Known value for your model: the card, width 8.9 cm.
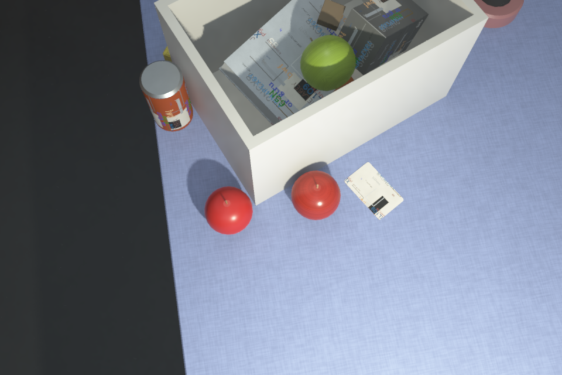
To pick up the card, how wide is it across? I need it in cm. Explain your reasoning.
True size = 8.9 cm (from the question)
No estimate is needed, so the answer is 8.9 cm.
